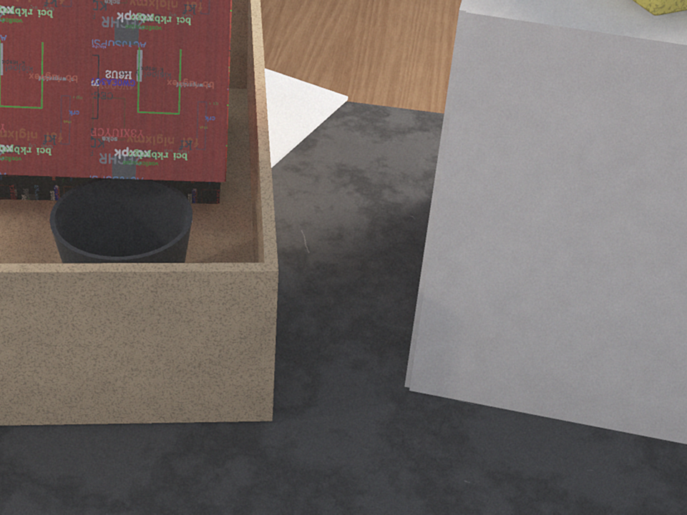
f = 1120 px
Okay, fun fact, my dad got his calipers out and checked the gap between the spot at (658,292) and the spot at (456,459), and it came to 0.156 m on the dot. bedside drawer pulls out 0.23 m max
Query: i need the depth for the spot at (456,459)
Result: 0.679 m
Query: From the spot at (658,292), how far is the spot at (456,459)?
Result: 0.156 m
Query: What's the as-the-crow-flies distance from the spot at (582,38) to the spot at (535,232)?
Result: 0.121 m
